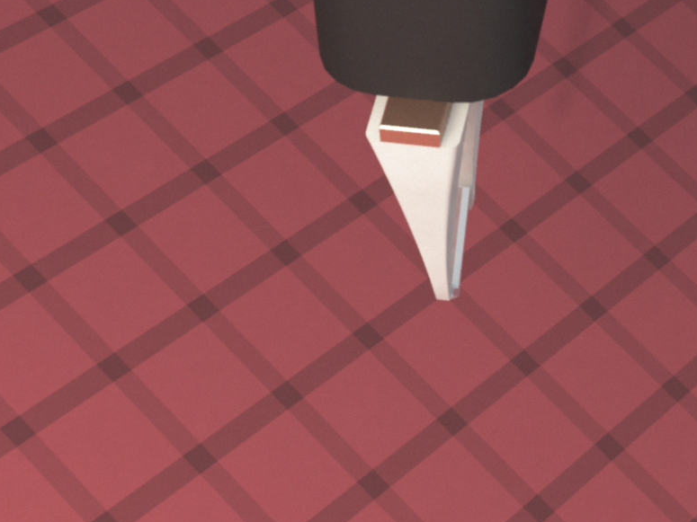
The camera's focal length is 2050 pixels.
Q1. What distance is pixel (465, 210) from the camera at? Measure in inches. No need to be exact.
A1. 25

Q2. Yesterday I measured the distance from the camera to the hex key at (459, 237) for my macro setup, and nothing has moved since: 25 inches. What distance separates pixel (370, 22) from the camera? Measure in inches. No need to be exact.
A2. 20

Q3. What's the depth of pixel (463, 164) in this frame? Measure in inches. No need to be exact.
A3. 25

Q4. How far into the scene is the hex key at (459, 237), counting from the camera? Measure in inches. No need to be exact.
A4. 25

